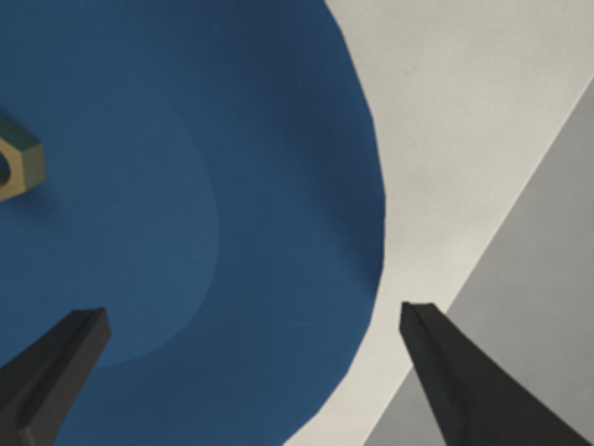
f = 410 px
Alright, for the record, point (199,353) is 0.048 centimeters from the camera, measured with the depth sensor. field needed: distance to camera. I think there's been a mix-up: it looks like 14.2 centimeters, not 0.048 centimeters.
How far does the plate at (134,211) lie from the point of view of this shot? Around 12.4 centimeters.
